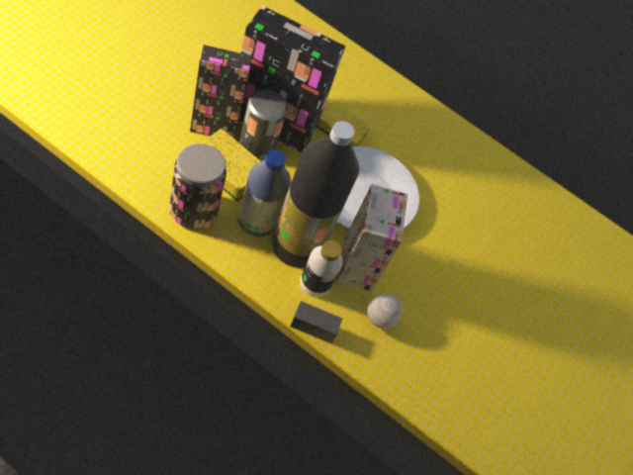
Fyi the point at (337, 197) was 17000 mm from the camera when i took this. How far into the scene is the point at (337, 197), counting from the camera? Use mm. I think there's been a mix-up: it looks like 1124 mm, not 17000 mm.
